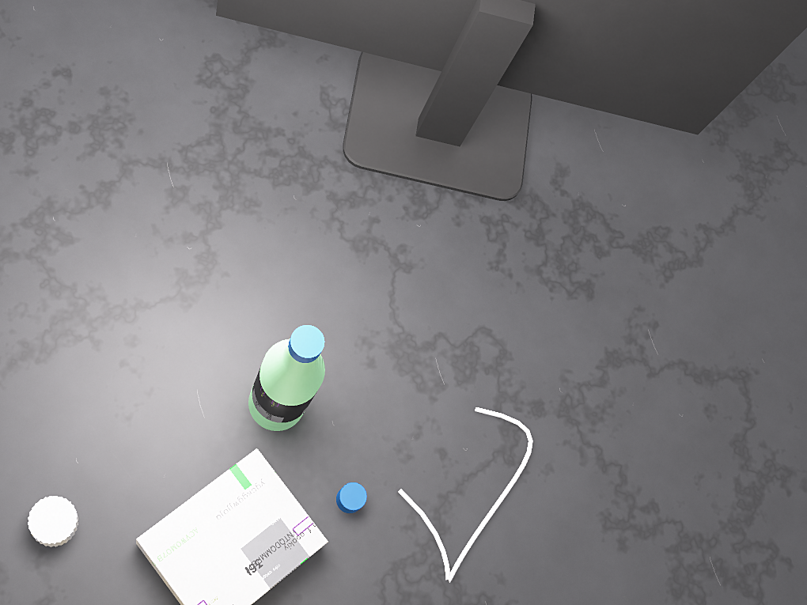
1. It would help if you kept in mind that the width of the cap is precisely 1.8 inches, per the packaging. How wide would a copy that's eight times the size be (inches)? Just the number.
14.4
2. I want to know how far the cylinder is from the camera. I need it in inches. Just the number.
46
